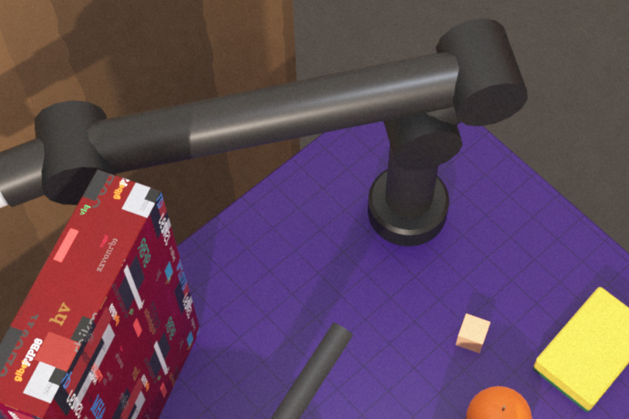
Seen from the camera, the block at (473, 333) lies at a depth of 1112 millimetres.
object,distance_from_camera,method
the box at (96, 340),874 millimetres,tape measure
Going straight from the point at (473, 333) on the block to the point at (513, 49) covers 1189 millimetres.
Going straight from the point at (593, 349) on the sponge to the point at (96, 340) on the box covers 518 millimetres.
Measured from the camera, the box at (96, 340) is 874 millimetres away.
